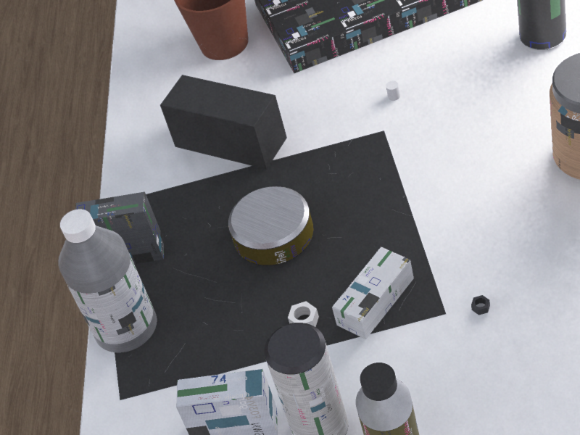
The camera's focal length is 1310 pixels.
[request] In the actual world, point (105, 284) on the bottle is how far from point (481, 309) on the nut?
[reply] ~358 millimetres.
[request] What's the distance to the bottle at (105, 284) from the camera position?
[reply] ~1232 millimetres.
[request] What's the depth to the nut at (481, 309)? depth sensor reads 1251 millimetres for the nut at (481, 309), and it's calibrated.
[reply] 1251 millimetres.
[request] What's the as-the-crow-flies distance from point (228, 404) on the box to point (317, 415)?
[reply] ~85 millimetres.
